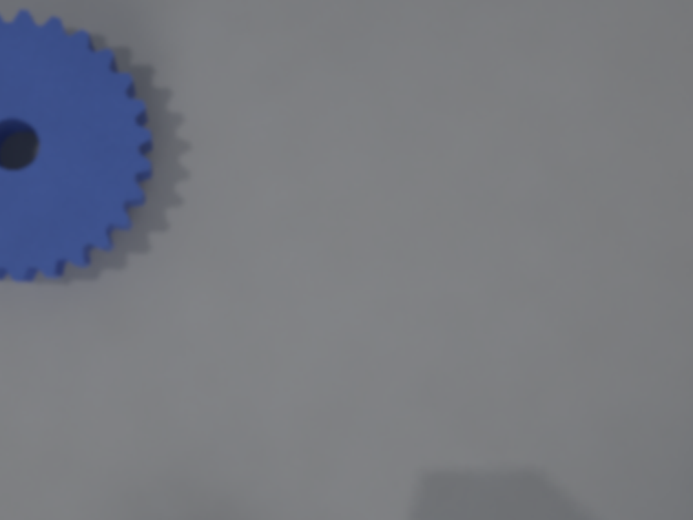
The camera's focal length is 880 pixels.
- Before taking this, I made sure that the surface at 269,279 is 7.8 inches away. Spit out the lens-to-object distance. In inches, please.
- 7.8 inches.
